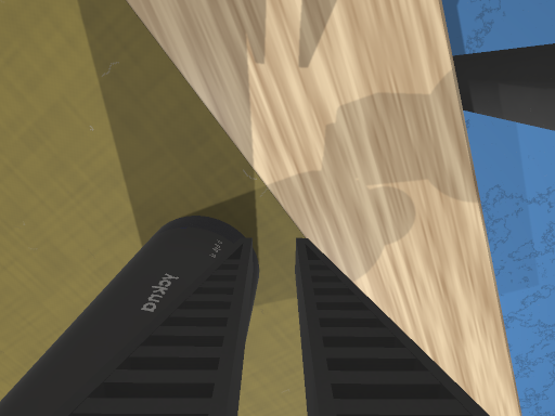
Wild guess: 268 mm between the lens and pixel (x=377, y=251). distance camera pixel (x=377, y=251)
Depth: 183 mm.

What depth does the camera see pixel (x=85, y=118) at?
Its depth is about 165 mm.

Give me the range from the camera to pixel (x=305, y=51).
The depth is 148 mm.

